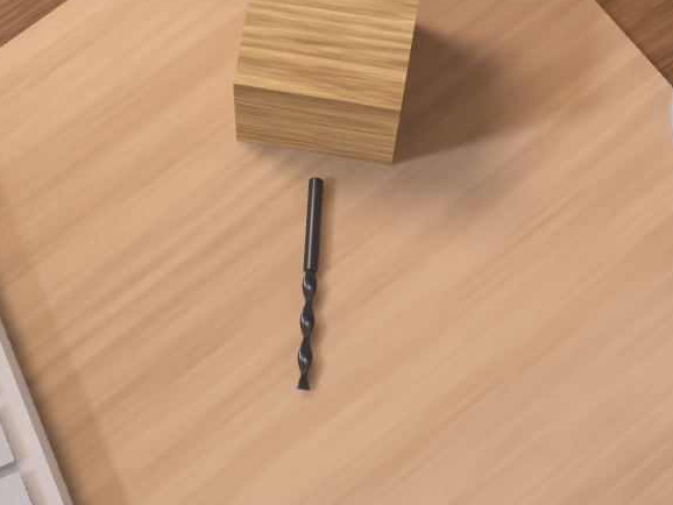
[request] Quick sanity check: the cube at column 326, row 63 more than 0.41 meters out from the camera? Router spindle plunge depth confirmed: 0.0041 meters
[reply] yes
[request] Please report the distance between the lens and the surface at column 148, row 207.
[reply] around 0.55 meters
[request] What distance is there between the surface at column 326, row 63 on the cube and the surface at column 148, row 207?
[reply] around 0.071 meters
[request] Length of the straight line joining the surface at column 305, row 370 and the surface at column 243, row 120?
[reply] around 0.071 meters
